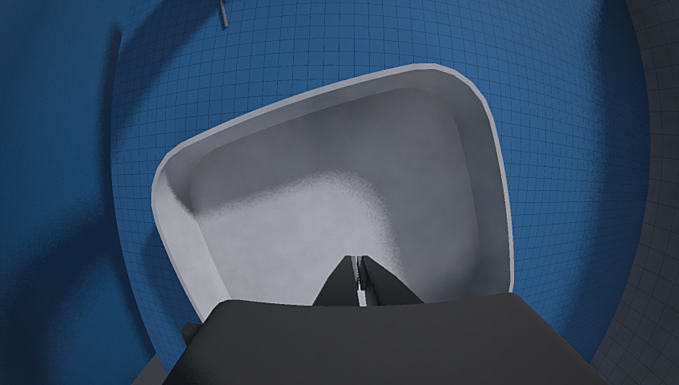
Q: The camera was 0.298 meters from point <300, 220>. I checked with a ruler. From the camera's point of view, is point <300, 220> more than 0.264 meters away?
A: yes
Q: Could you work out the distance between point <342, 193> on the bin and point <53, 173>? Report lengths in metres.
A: about 0.716 meters
